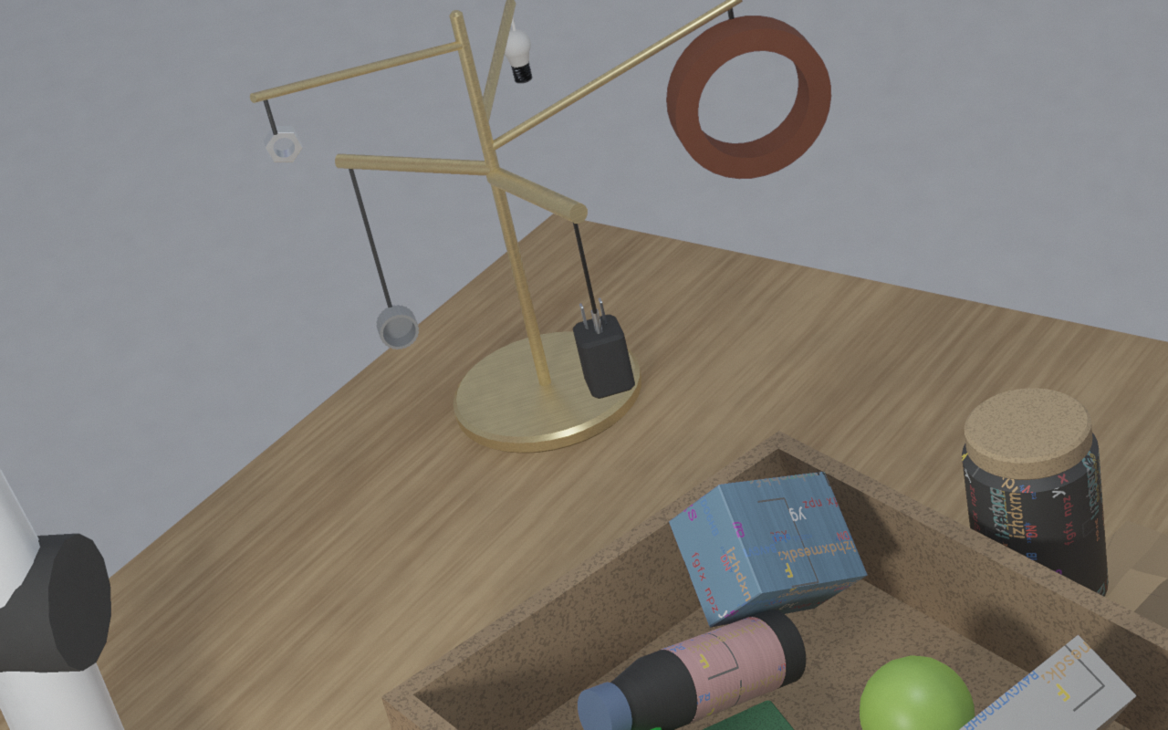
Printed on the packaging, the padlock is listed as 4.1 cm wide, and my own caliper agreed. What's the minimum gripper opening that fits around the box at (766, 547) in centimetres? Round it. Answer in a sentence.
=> That'd be about 9 cm.
